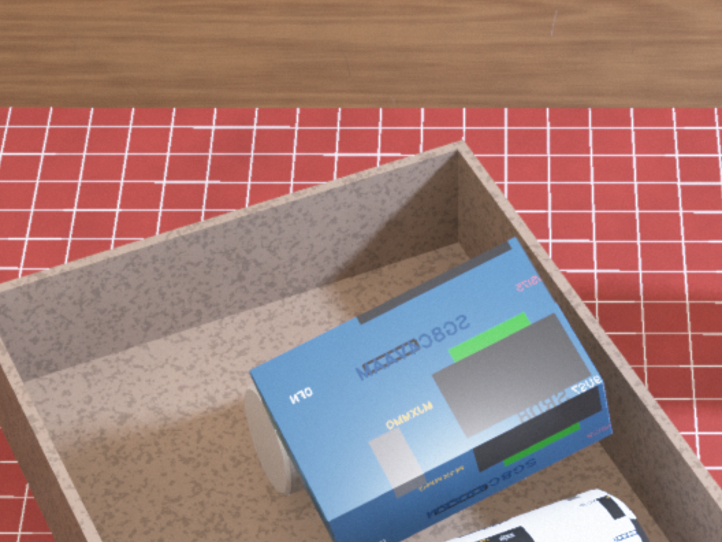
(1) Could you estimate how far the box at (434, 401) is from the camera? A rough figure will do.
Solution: 1.3 metres
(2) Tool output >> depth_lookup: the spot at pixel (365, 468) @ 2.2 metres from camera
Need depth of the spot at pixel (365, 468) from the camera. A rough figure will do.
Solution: 2.2 metres
